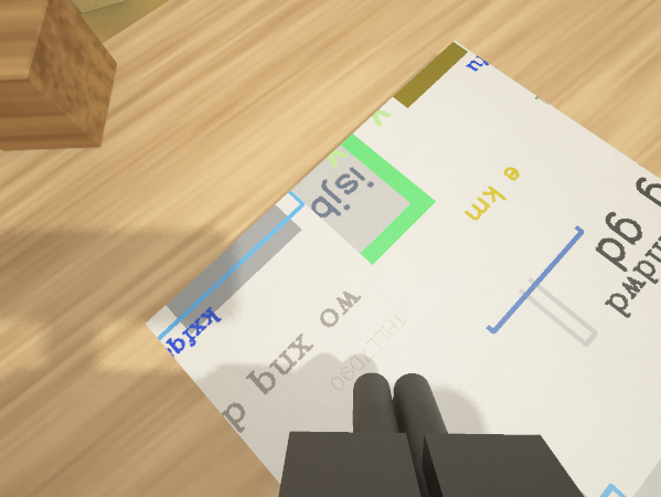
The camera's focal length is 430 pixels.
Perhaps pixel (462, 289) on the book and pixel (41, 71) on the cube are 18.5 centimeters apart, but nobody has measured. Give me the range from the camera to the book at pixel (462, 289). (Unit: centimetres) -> 12
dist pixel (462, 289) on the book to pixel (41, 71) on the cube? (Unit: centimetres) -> 13.9
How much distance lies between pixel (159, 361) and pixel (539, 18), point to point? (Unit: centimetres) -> 18
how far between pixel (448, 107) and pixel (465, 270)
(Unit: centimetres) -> 5.5
